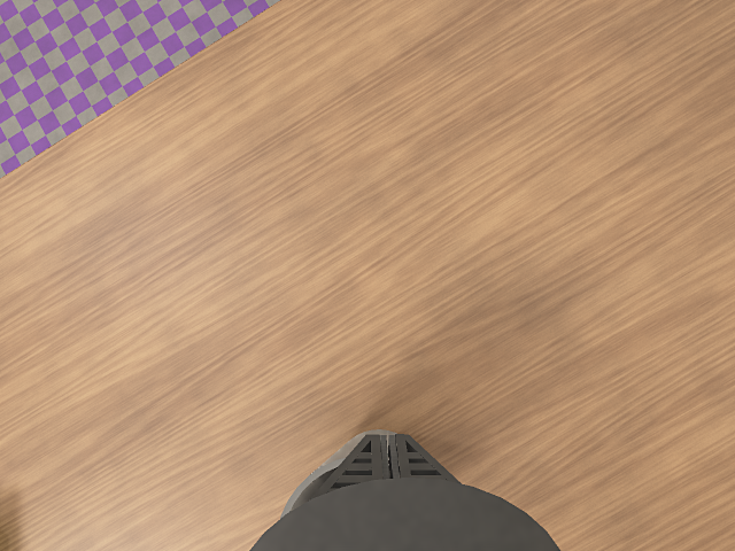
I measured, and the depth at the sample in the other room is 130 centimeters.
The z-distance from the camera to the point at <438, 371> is 31 centimeters.
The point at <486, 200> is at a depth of 32 centimeters.
